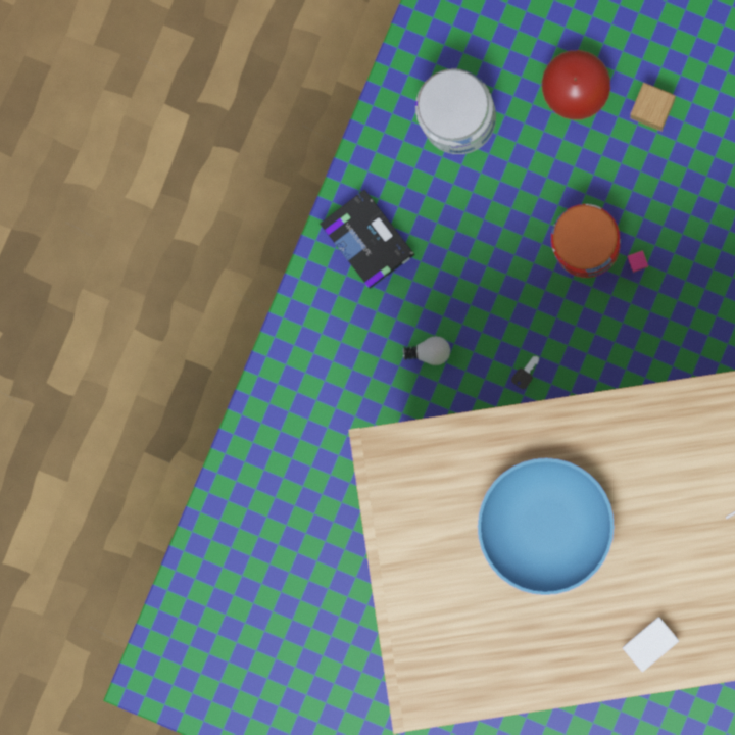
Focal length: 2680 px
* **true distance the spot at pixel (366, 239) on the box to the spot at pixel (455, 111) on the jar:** 0.19 m.
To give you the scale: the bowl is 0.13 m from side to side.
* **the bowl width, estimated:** 0.13 m.
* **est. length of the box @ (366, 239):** 0.1 m.
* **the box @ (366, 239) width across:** 0.07 m.
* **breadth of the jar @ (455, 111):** 0.09 m.
